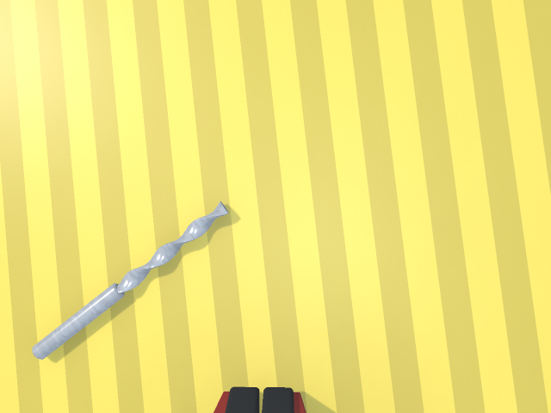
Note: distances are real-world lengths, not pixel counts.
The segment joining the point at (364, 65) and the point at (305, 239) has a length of 4.9 cm.
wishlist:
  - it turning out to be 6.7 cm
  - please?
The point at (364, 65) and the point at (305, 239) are 4.9 cm apart.
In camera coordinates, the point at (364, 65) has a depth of 14.4 cm.
